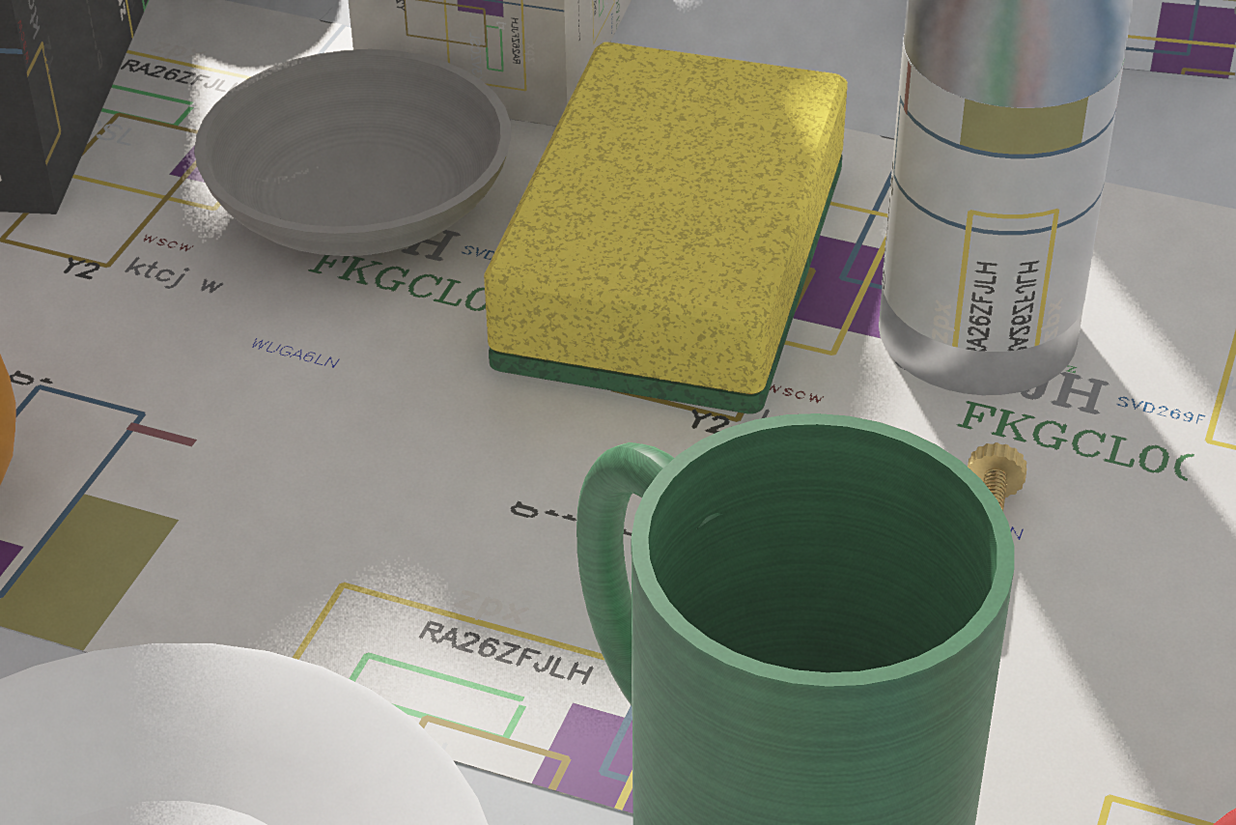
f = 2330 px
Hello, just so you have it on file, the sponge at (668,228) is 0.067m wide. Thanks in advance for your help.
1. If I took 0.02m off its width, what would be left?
0.047m
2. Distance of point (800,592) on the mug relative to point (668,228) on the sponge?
0.137m
